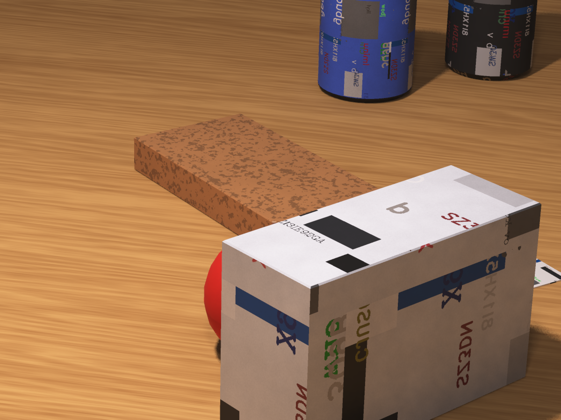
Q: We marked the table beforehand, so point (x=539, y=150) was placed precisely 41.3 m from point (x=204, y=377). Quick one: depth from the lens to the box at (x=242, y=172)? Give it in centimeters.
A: 115.2 centimeters.
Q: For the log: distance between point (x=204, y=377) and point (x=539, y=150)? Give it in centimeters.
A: About 41.3 centimeters, going by the photo. Is 41.3 m a typo?
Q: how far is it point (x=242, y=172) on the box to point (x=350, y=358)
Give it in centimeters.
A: 31.7 centimeters.
